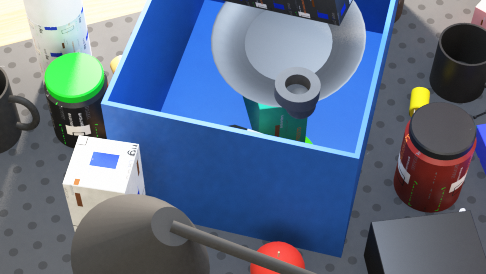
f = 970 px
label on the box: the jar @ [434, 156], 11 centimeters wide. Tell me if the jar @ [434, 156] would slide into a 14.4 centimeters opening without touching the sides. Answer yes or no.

Yes

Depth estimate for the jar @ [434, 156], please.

149.3 centimeters

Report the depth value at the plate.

163.9 centimeters

